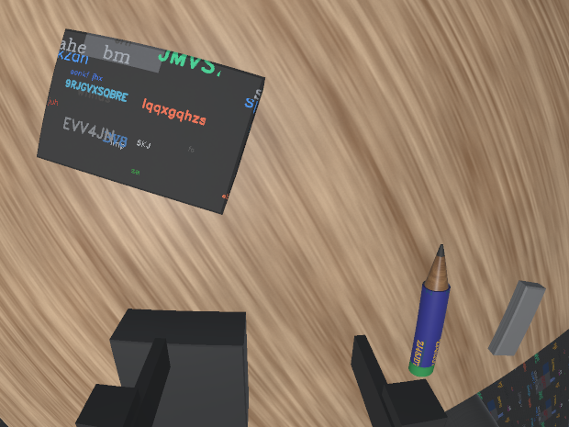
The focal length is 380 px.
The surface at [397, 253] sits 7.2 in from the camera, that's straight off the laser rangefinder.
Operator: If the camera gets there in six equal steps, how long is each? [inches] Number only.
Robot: 1.2
